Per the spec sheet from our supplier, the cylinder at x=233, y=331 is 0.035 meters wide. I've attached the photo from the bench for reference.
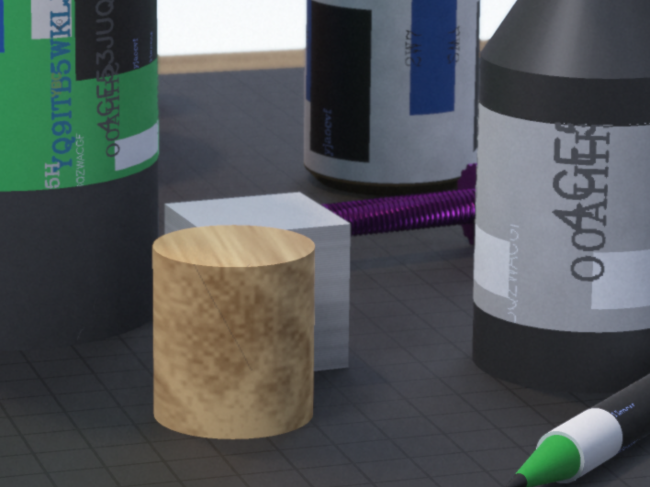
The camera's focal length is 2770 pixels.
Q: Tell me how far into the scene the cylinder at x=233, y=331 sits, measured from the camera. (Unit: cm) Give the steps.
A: Real size ≈ 3.5 cm (from the question)
Edge pixels: (153, 332), (313, 332)
Apparent size = 313 - 153 = 160 px
Distance = focal length × real size / apparent size = 2770 × 3.5 / 160 = 60.6 cm
